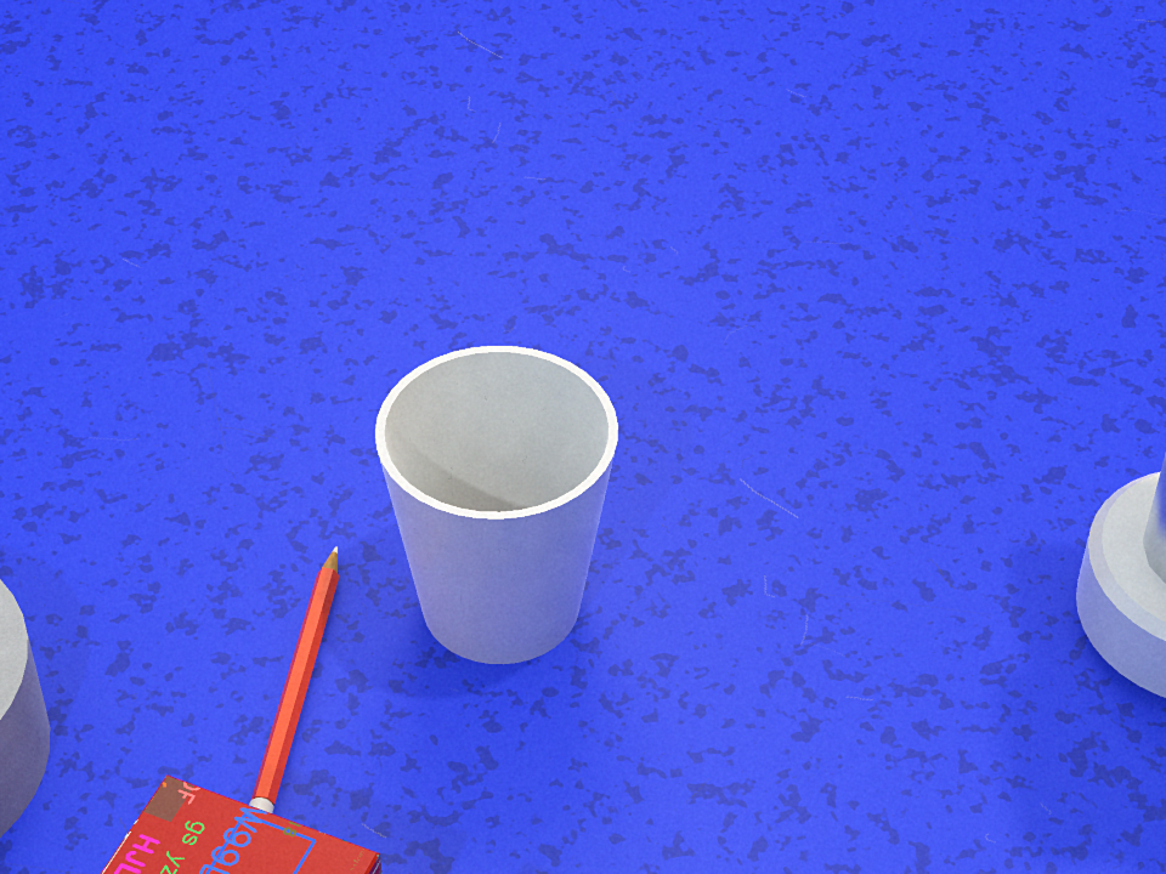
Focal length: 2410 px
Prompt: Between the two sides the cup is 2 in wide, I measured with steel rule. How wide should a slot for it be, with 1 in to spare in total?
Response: 3 in

